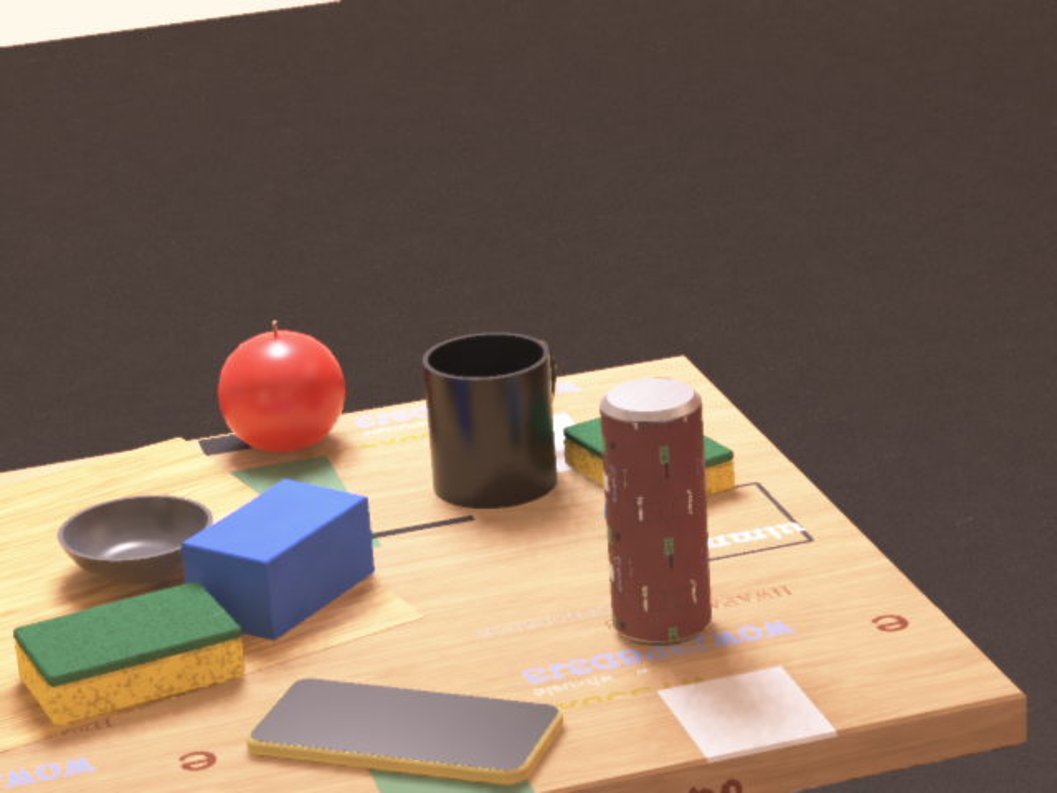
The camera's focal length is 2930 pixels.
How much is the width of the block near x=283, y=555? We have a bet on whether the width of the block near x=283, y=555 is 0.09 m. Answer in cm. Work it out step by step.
Distance ≈ 160.7 cm
Edges: (214, 600), (367, 505)
Size in pixels = √((367 − 214)² + (600 − 505)²) = 180 px
True size = distance × size in pixels / focal length = 160.7 × 180 / 2930 = 9.9 cm
